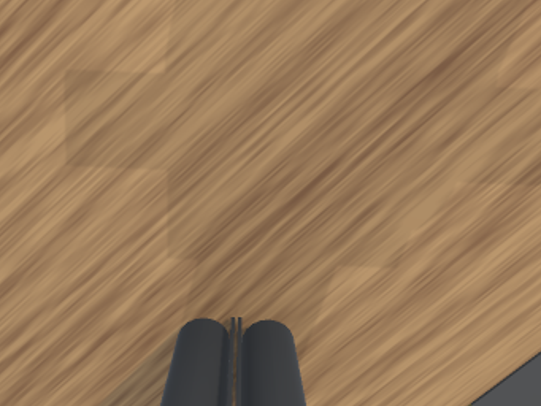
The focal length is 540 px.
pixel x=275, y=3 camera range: 11.1 cm
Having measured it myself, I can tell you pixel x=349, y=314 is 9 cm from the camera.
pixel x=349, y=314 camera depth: 9 cm
